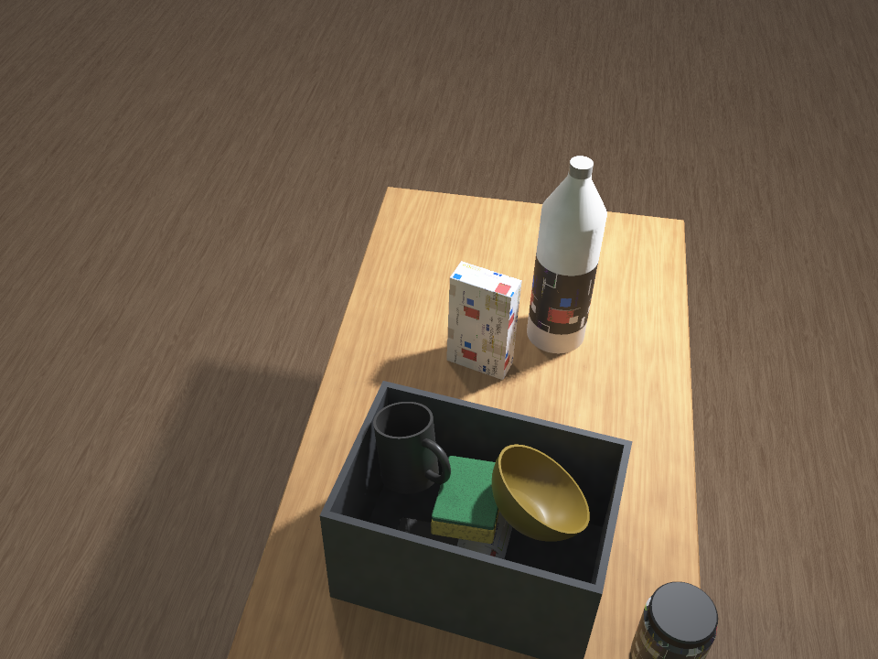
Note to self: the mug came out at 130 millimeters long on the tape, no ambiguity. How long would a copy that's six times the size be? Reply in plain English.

It works out to 780 millimeters.

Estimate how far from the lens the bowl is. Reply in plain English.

It's 1310 millimeters away.

